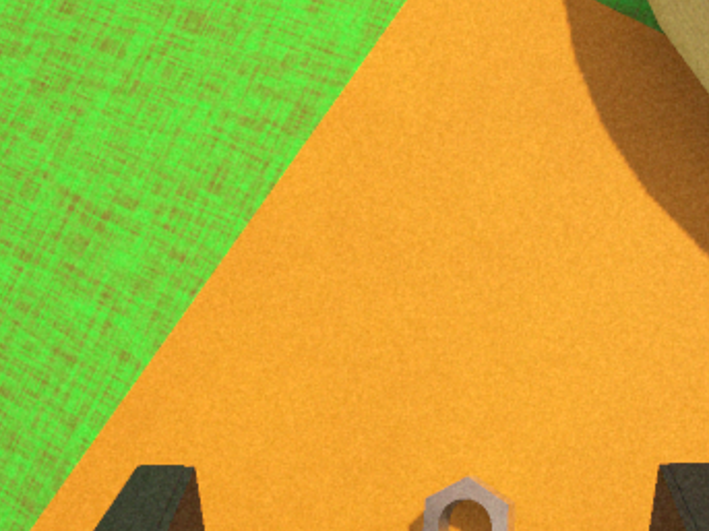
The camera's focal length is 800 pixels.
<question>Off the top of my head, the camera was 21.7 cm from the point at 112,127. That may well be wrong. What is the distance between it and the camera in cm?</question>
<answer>25.4 cm.</answer>
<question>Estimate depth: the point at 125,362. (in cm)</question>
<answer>23.2 cm.</answer>
